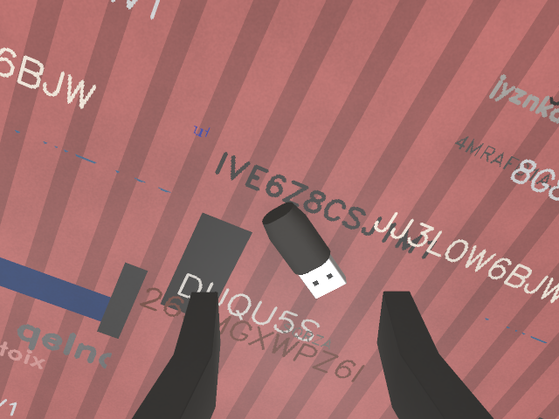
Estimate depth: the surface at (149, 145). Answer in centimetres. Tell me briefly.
Approximately 18.7 cm.
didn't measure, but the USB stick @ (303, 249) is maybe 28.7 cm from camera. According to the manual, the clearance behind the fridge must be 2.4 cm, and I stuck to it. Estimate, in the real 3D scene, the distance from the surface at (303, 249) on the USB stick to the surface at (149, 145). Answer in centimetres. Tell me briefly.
5.8 cm
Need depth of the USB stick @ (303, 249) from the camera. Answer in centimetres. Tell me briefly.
About 19.3 cm from the camera.
